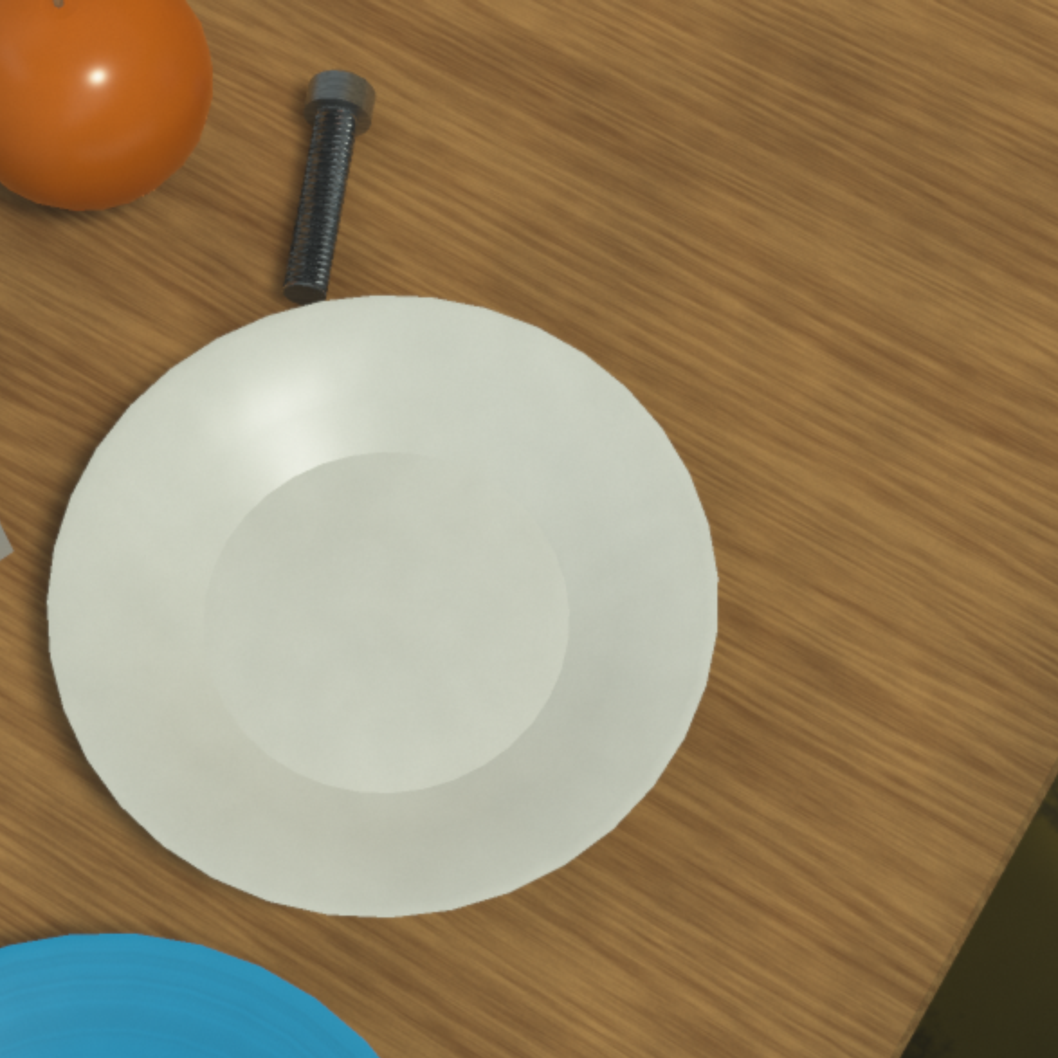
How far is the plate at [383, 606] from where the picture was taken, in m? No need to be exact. 0.58
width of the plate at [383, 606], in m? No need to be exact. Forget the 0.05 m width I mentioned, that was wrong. 0.16
